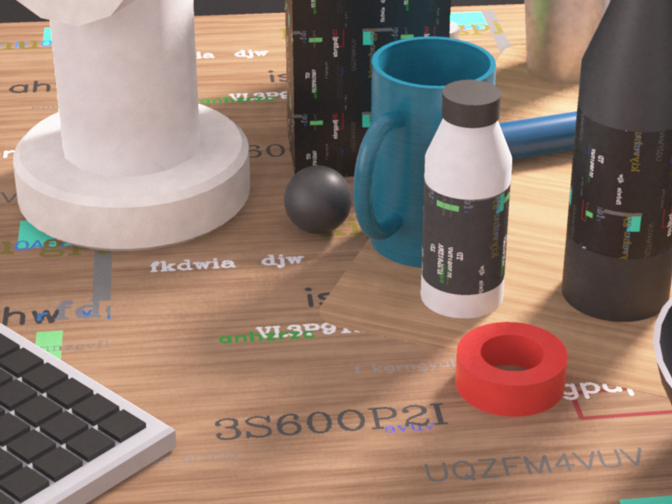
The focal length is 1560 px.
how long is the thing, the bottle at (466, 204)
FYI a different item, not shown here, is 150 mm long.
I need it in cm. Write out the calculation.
Distance from the camera: about 82.6 cm
Opposite edges: (462, 318), (471, 80)
Apparent size = sqrt((471 - 462)^2 + (318 - 80)^2) = 238 px
True size = distance from the camera * apparent size / focal length = 82.6 * 238 / 1560 = 12.6 cm
